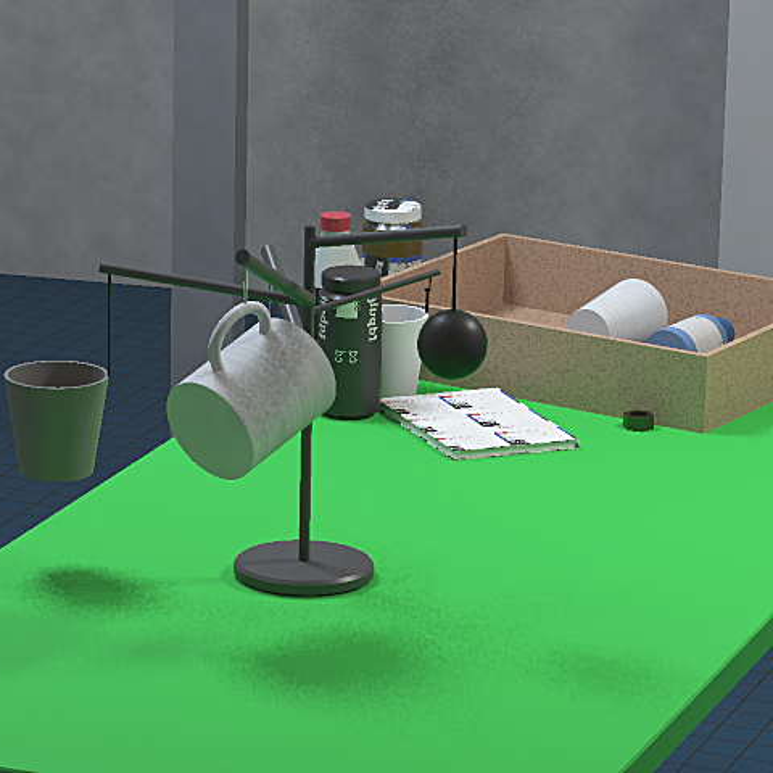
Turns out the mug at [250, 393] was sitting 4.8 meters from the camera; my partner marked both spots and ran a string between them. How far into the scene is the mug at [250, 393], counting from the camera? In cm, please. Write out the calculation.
Depth = 480.0 cm (from the question)
There's nothing to calculate: the depth is 480.0 cm.
